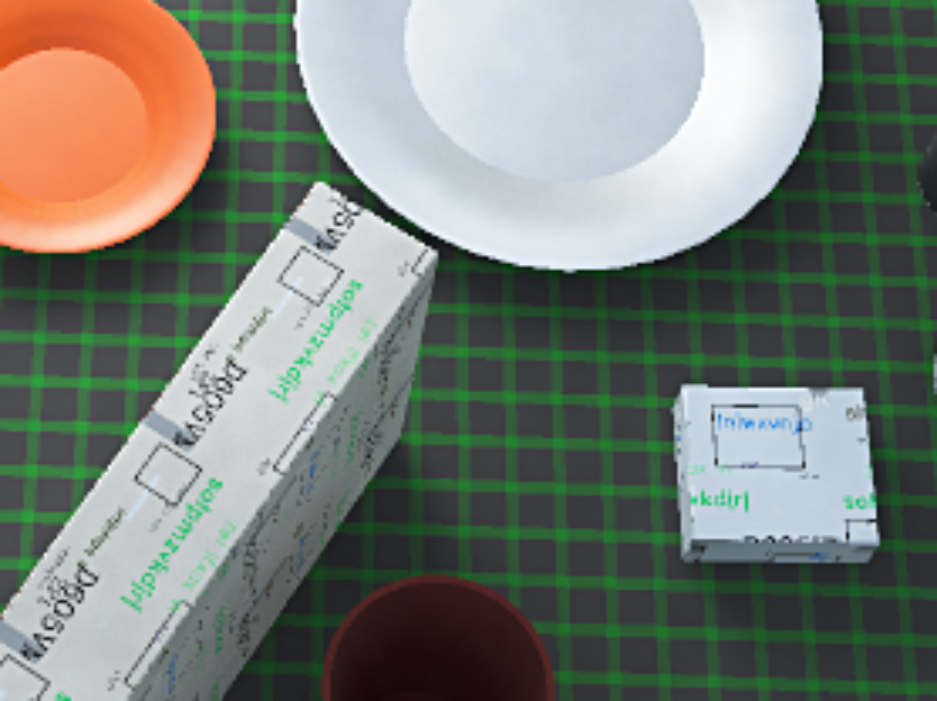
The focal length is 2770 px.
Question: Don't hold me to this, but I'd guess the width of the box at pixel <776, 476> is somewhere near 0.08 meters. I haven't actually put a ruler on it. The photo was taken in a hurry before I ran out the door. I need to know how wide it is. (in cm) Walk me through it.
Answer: Depth ≈ 122.1 cm
Opposite edges: (679, 475), (871, 475)
Apparent span = 871 - 679 = 192 px
Actual span = depth × apparent span / focal length = 122.1 × 192 / 2770 = 8.5 cm
